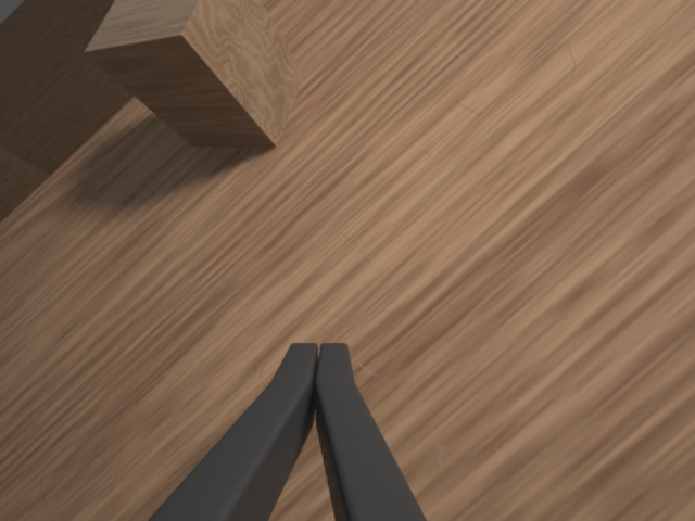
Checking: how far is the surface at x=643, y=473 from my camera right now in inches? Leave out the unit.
4.2

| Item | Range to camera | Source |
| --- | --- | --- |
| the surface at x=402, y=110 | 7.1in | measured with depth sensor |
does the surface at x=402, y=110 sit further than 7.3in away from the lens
No.

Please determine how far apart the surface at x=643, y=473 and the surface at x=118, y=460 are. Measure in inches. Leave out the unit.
7.7

